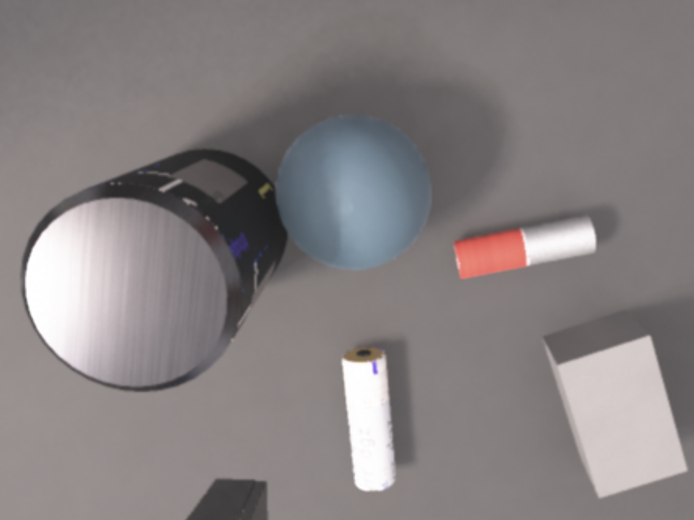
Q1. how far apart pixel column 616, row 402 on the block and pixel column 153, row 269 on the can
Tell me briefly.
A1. My estimate is 21.5 centimeters.

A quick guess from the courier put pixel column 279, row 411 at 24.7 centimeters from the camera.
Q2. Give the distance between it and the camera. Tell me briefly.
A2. 37.4 centimeters from the camera.

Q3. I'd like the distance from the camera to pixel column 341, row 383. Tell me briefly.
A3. Approximately 36.7 centimeters.

